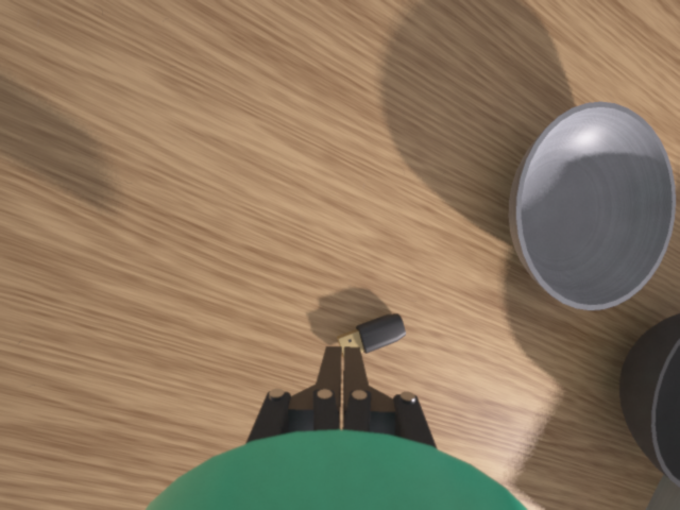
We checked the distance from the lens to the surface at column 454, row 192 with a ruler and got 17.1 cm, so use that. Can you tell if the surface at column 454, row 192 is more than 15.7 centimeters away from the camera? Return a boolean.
true
